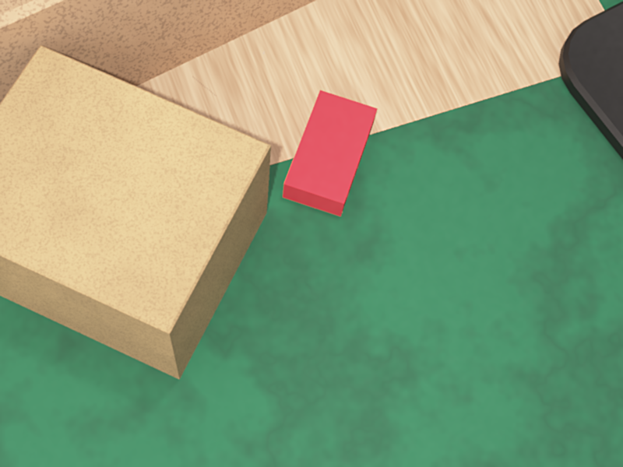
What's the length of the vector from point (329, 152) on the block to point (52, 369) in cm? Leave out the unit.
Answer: 14
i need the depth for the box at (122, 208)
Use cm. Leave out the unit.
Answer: 33.1
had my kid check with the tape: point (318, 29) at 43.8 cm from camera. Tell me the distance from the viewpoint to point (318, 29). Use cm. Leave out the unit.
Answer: 43.8
